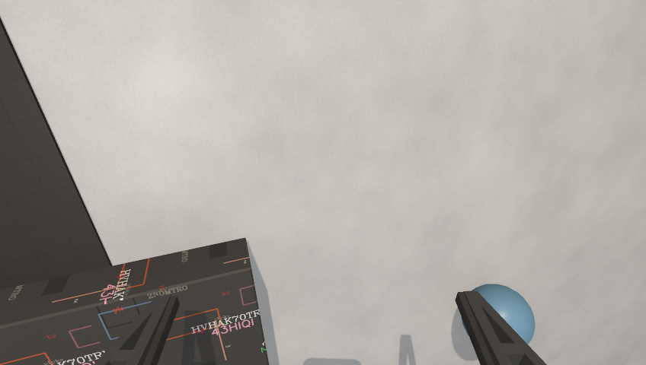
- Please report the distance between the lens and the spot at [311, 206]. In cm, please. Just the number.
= 17.5
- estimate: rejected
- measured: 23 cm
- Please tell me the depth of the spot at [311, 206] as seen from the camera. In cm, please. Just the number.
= 23
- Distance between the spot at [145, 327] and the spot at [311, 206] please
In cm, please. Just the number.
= 11.6
